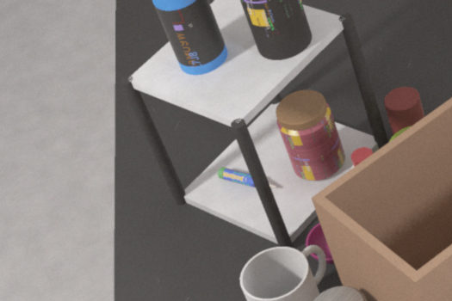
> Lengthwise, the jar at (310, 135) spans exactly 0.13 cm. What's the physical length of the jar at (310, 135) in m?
It looks closer to 0.13m, so I'd double-check that 0.13 cm.
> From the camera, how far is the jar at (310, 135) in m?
Approx. 1.79m
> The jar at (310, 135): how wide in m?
Approx. 0.08m
